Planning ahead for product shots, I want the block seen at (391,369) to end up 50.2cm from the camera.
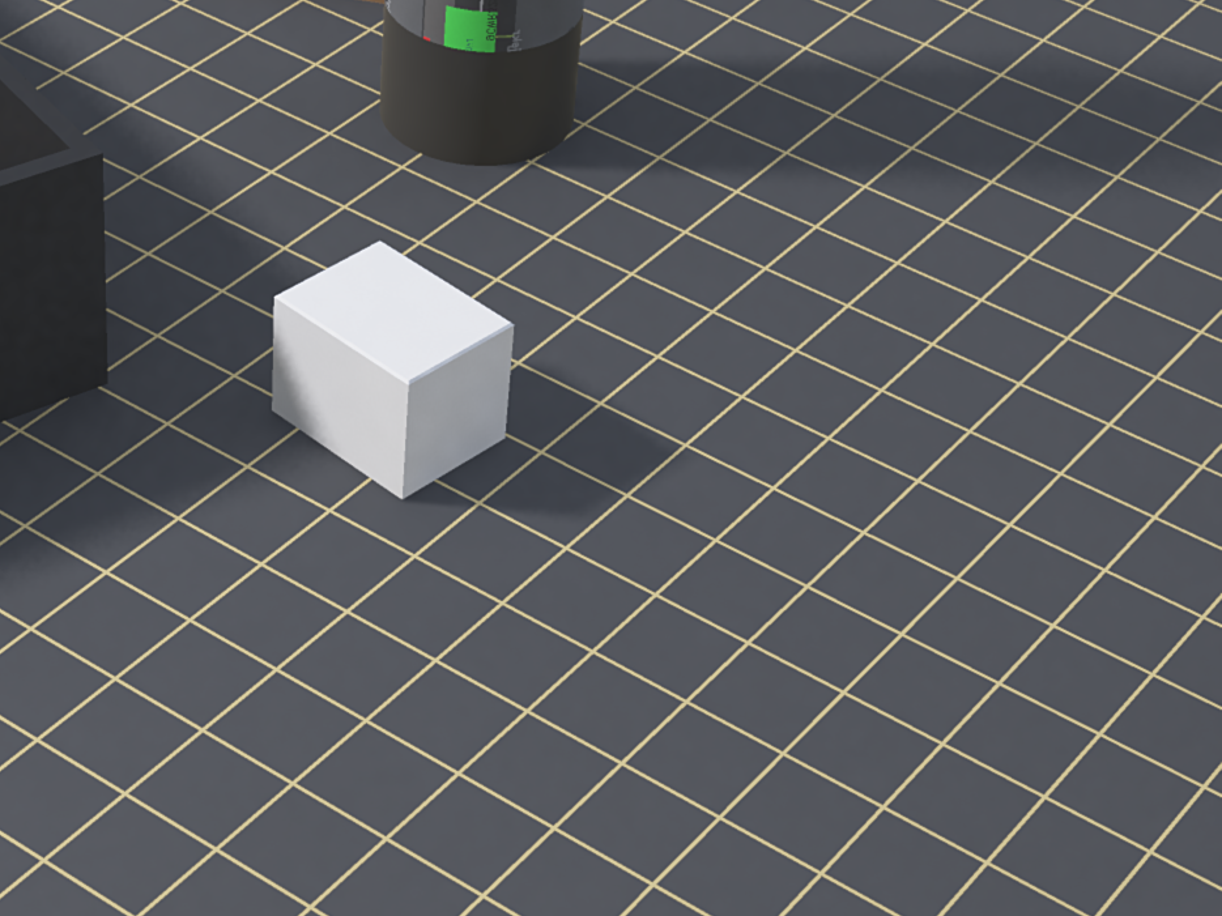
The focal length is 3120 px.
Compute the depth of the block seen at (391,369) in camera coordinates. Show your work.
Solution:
Real size: about 7.1 cm
Opposite edges: (281, 294), (500, 440)
Size in the image = sqrt((500 - 281)^2 + (440 - 294)^2) = 263 px
Depth = focal length * real size / size in the image = 3120 * 7.1 / 263 = 84.2 cm
